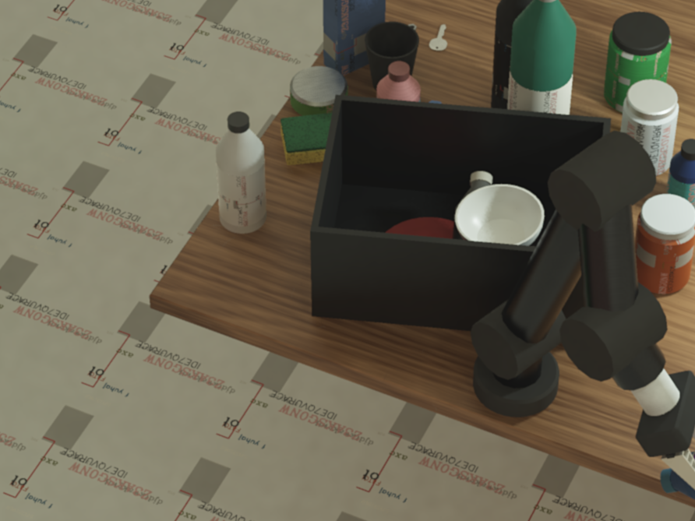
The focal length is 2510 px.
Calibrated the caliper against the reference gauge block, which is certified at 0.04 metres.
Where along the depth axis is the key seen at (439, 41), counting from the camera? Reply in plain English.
The depth of the key seen at (439, 41) is 3.78 metres.
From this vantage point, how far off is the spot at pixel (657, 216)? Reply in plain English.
The distance from the camera to the spot at pixel (657, 216) is 3.37 metres.
